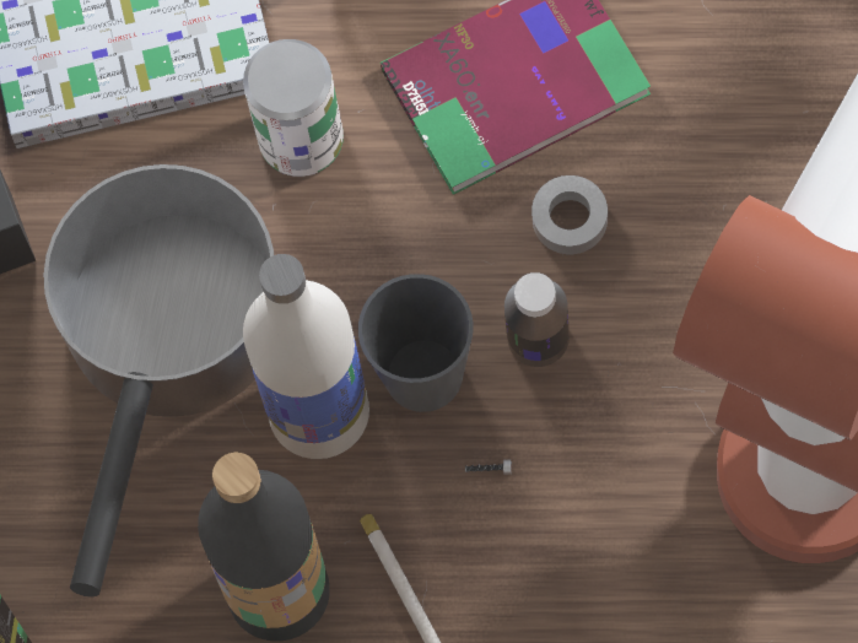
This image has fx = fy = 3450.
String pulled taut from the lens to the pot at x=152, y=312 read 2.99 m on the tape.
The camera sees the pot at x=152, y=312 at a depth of 2.99 m.
